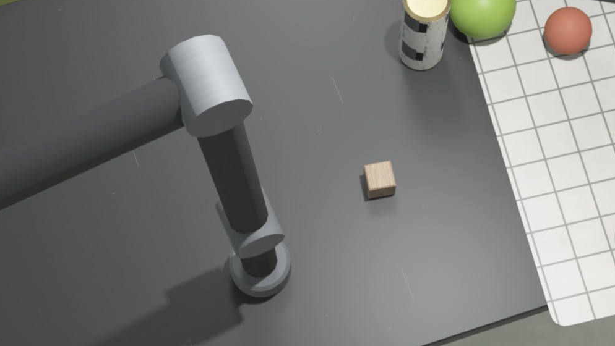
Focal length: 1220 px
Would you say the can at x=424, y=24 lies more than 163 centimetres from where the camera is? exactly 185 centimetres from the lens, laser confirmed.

Yes

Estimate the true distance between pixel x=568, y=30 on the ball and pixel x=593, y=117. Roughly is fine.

15 centimetres

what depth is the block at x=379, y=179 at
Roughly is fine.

190 centimetres

